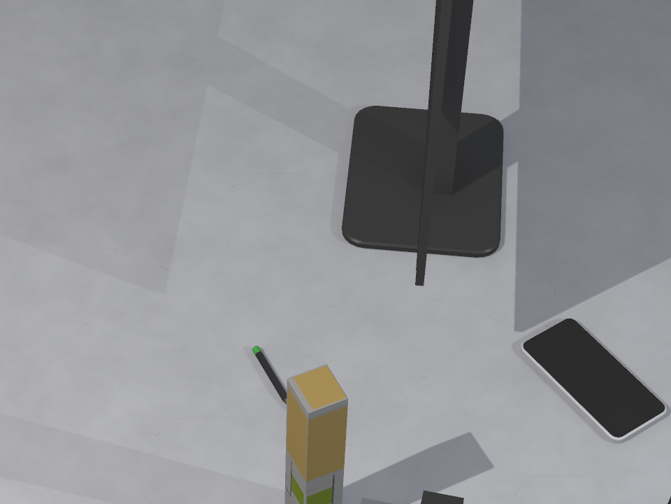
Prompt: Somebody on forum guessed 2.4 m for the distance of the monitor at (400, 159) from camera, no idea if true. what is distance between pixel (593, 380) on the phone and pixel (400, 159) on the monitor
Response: 0.36 m

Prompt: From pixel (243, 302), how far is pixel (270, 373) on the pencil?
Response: 0.11 m

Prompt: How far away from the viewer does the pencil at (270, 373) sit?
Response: 1.78 m

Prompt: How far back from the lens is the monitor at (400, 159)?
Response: 1.99 m

